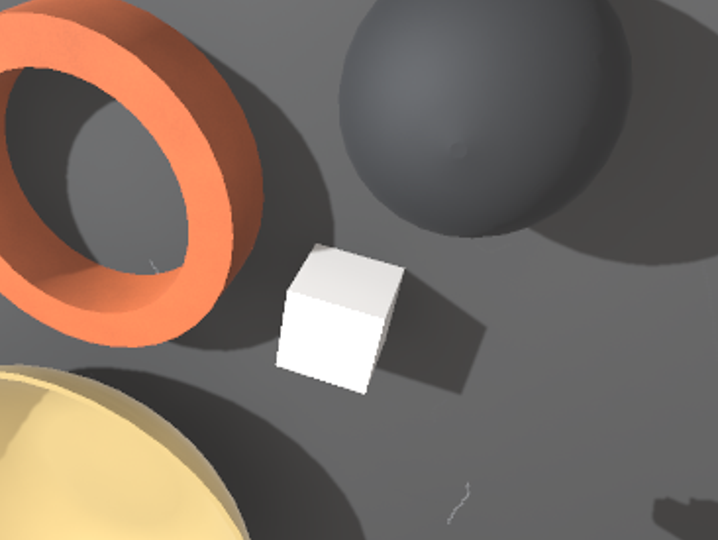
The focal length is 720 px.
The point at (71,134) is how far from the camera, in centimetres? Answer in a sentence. It's roughly 21.6 centimeters from the lens.
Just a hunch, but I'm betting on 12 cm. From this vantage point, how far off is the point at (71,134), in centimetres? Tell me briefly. 21.6 centimeters from the camera.
